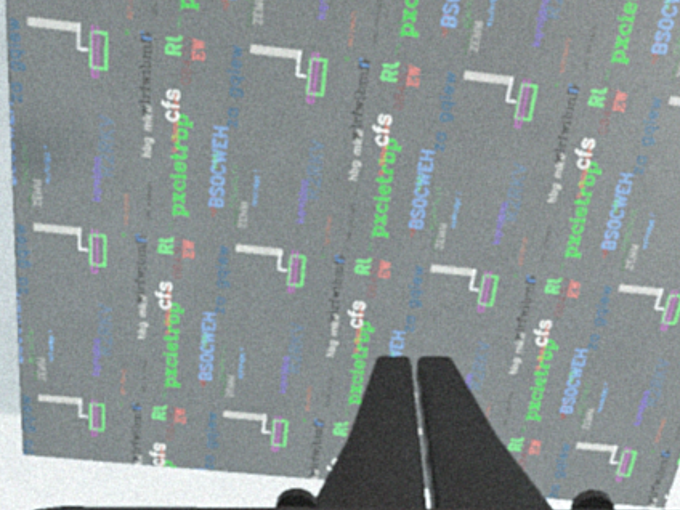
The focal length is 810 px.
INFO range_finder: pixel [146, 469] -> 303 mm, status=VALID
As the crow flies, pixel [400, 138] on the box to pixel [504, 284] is 56 mm.
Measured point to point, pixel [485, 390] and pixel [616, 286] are 53 mm apart.
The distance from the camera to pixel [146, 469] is 303 mm.
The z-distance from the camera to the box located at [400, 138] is 226 mm.
